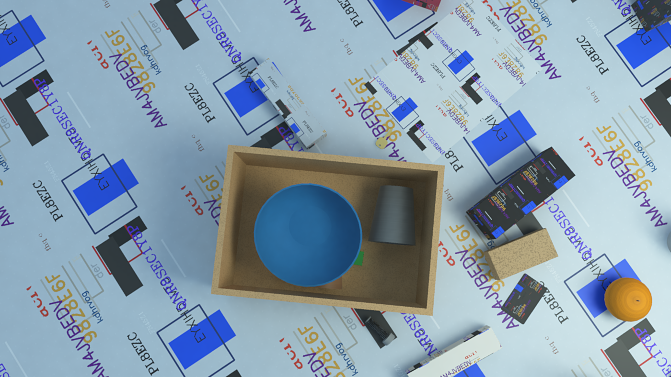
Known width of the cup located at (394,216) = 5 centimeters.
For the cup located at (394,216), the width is 5 centimeters.
